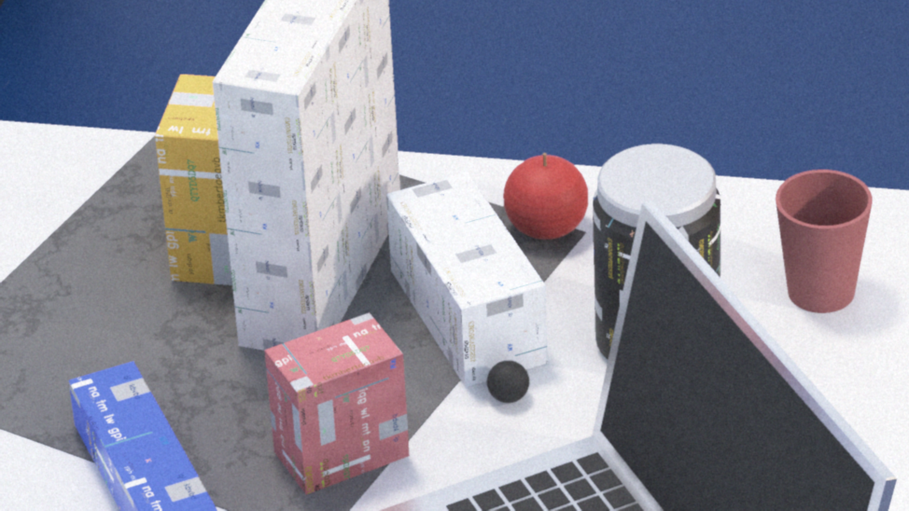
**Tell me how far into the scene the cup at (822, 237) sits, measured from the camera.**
Along the camera's viewing axis, the cup at (822, 237) is 7.9 feet out.

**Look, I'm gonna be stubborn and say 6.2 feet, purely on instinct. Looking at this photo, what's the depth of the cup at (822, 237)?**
The distance from the camera to the cup at (822, 237) is 7.9 feet.

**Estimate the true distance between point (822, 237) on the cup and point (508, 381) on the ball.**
Straight-line distance, point (822, 237) on the cup to point (508, 381) on the ball: 0.8 feet.

